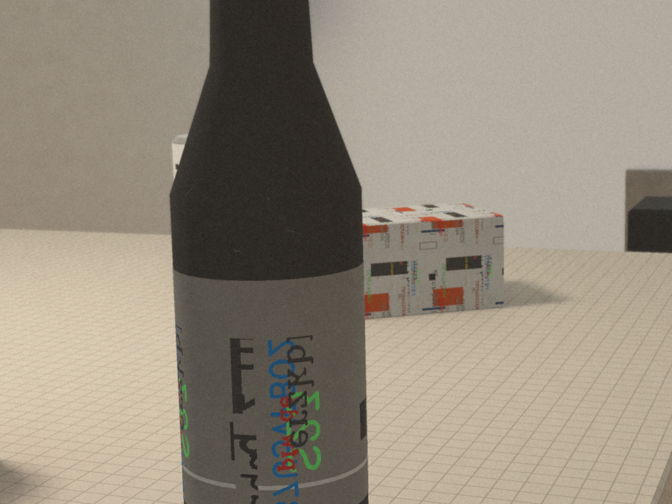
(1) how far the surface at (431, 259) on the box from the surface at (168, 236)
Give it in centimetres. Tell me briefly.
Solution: Looks like 43.4 cm.
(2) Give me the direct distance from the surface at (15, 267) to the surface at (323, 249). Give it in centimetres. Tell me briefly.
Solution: Approximately 74.8 cm.
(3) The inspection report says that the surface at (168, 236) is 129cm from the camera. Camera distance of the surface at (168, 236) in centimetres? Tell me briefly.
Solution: The stated value is 129 cm.
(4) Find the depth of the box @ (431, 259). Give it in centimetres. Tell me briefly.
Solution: 89.8 cm from the camera.
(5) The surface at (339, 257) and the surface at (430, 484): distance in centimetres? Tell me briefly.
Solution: It comes to 19.2 cm.
